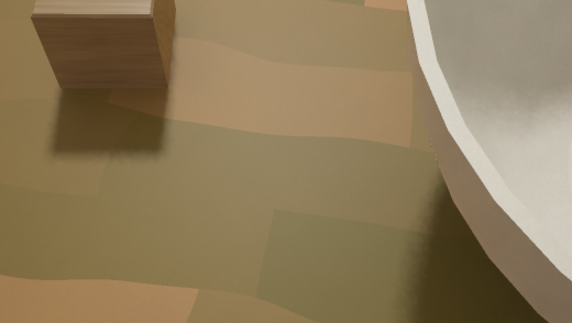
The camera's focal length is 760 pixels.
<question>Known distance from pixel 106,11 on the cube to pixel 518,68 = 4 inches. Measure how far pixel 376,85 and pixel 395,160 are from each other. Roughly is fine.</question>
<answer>1 inch</answer>
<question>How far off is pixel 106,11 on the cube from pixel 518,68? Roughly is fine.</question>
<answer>4 inches</answer>
